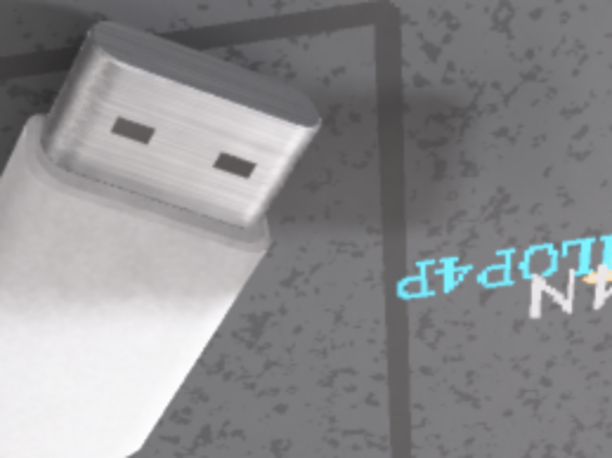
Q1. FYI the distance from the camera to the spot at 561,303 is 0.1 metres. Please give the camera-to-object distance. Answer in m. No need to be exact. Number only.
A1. 0.1

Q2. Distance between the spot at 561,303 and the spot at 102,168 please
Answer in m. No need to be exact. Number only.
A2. 0.04

